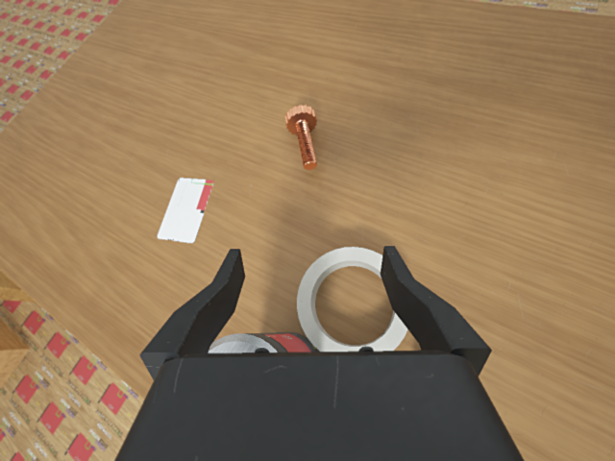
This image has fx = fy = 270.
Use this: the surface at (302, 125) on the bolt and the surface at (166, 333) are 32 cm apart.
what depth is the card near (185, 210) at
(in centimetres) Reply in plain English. The card near (185, 210) has a depth from the camera of 39.7cm.
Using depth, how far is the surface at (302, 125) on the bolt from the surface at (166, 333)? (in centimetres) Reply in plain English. The Euclidean distance from the surface at (302, 125) on the bolt to the surface at (166, 333) measures 32cm.
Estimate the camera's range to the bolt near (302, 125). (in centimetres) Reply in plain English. Relative to the camera, the bolt near (302, 125) sits at a depth of 37.1cm.
